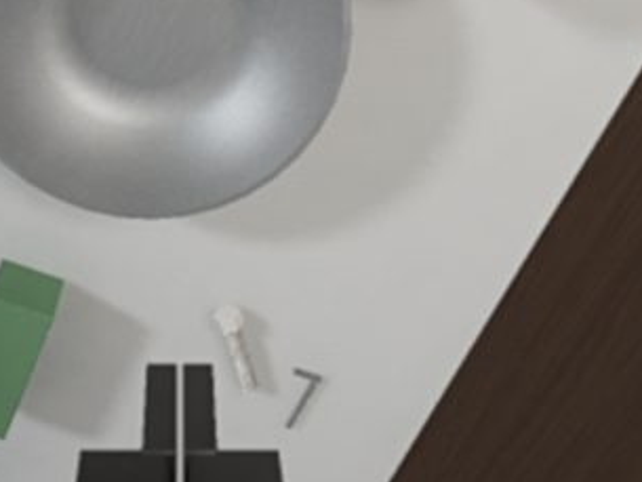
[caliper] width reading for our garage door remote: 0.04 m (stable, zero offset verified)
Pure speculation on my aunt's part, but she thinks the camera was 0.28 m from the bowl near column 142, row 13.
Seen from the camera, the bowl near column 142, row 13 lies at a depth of 0.31 m.
